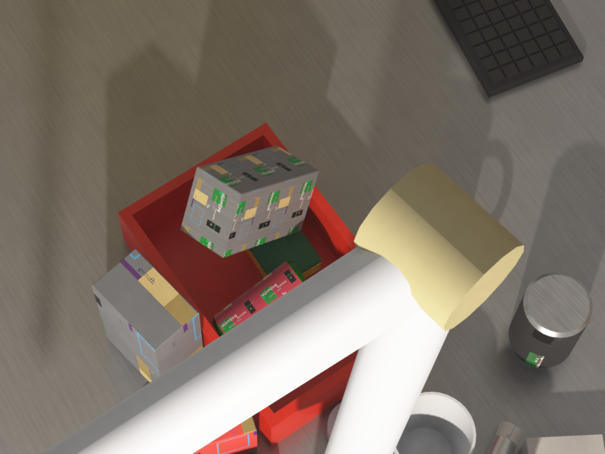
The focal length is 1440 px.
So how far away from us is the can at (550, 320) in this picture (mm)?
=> The depth is 1520 mm.
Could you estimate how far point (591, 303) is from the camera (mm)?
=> Roughly 1532 mm from the viewpoint.
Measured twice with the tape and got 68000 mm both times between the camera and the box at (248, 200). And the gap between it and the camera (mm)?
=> It looks closer to 1504 mm, so I'd double-check that 68000 mm.
